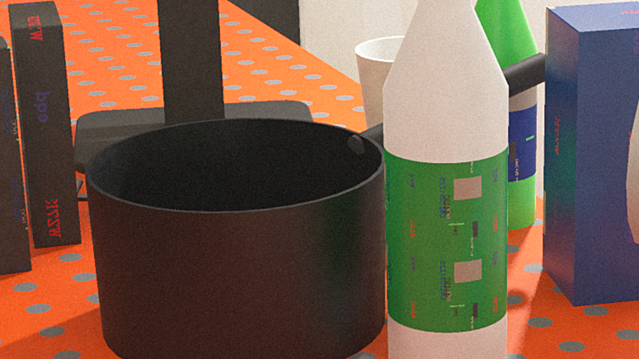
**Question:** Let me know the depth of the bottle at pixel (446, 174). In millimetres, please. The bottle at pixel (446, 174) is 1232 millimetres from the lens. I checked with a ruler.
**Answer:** 1232 millimetres.

